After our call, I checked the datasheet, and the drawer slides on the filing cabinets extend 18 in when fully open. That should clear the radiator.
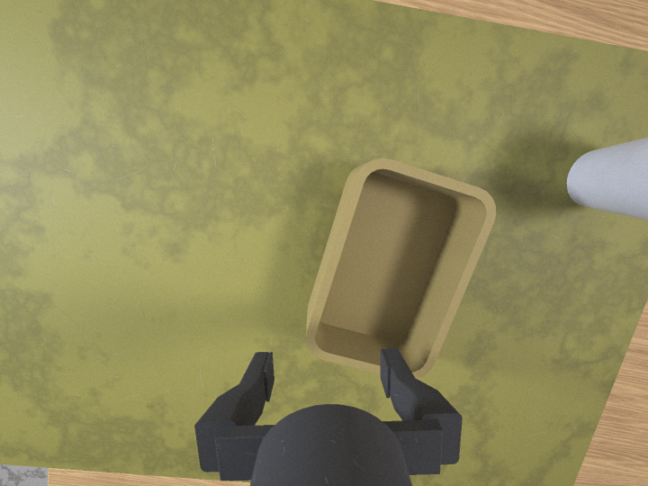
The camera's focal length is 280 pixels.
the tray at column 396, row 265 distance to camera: 9.7 in
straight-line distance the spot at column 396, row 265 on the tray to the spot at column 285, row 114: 6.1 in
